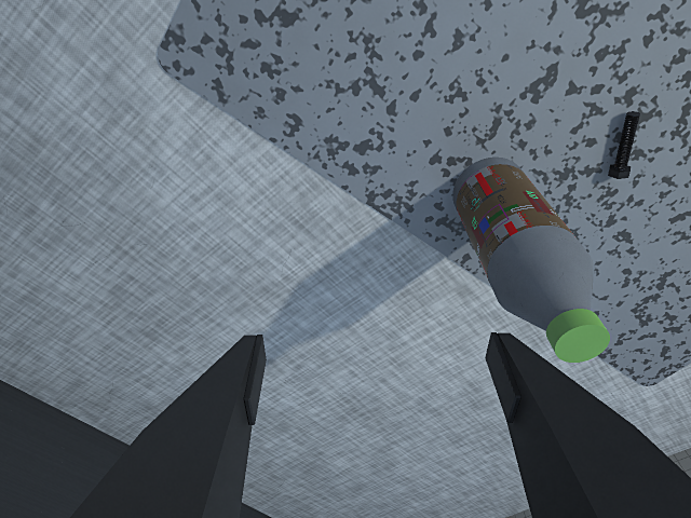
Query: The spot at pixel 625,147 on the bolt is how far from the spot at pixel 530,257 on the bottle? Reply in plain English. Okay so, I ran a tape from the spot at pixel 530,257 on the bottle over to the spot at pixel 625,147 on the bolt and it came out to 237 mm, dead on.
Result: I get 237 mm.
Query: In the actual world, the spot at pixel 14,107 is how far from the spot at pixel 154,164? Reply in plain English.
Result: I get 148 mm.
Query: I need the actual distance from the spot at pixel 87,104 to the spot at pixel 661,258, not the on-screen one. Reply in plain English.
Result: Straight line: 735 mm.
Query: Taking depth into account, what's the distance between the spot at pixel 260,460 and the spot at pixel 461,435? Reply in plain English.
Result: 383 mm
